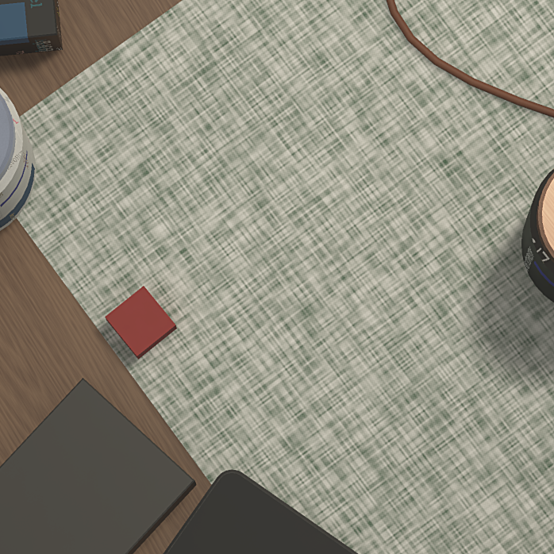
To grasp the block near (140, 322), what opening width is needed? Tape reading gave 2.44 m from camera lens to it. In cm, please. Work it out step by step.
Distance from the camera = 244.0 cm (given)
Opposite edges: (121, 338), (160, 306)
Apparent size = √((160 − 121)² + (338 − 306)²) = 50 px
Focal length ≈ 3460 px
Physical size = distance from the camera × apparent size ÷ focal length = 244.0 × 50 ÷ 3460 = 3.5 cm
